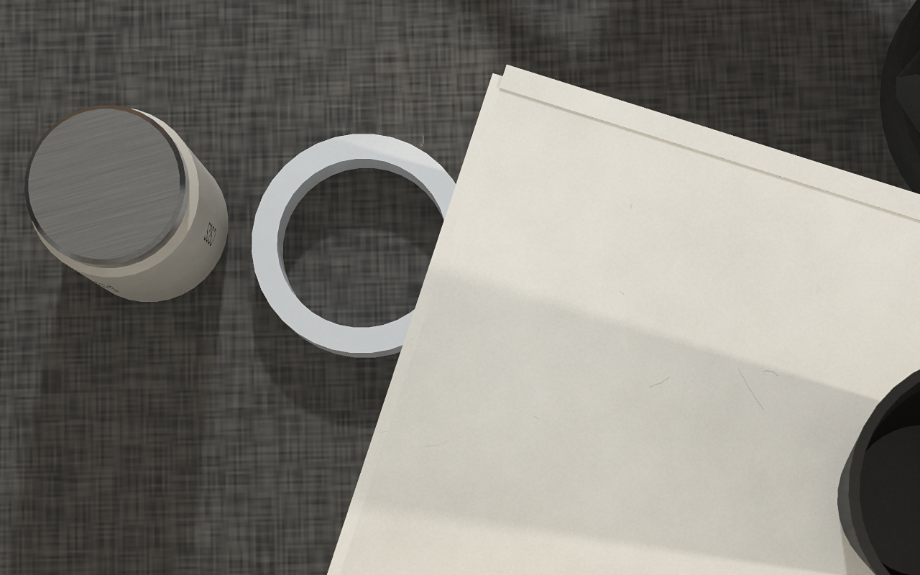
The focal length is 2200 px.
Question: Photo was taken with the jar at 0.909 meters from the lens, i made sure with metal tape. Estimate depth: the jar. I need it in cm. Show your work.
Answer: Distance ≈ 90.9 cm (as stated)
There's nothing to calculate: the depth is 90.9 cm.
